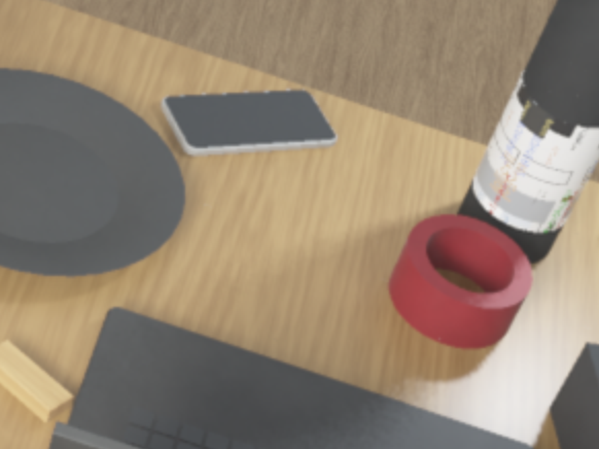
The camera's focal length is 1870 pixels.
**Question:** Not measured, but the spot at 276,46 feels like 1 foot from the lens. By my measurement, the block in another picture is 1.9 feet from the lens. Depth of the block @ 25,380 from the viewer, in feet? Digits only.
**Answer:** 4.4

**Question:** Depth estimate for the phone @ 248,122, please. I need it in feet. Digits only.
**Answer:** 5.4

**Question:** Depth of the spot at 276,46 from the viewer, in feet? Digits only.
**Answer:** 10.3

